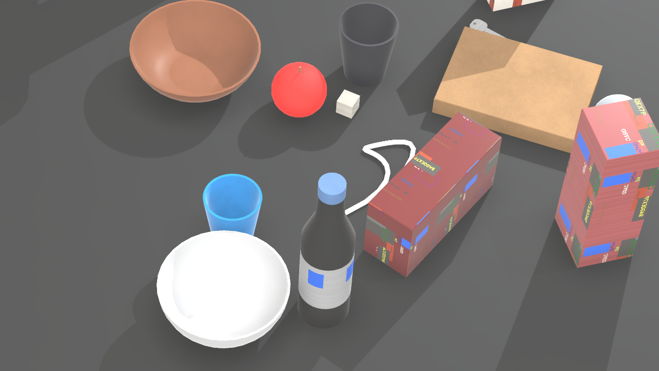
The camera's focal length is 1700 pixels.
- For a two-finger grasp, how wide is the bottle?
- roughly 6 cm
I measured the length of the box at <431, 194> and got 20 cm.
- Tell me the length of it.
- 20 cm
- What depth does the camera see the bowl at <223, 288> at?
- roughly 194 cm
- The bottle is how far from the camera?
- roughly 181 cm
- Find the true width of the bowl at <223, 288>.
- roughly 15 cm
